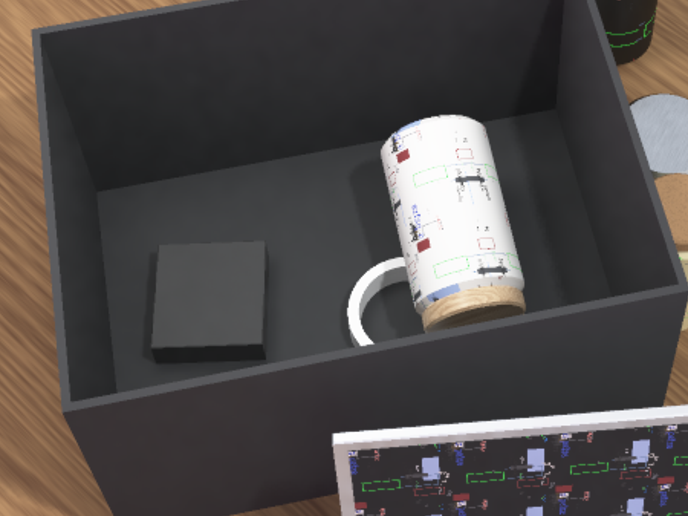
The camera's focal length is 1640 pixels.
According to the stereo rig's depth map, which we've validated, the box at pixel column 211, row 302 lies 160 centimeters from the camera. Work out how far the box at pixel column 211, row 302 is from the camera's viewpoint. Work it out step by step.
Depth ~ 160.0 cm (given)
Answer: 160.0 cm
